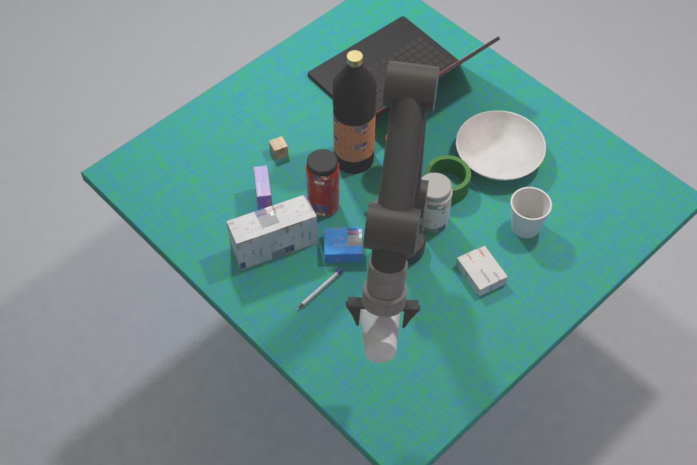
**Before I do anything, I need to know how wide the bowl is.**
Something like 0.19 m.

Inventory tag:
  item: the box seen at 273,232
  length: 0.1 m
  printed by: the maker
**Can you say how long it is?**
It's 0.1 m long.

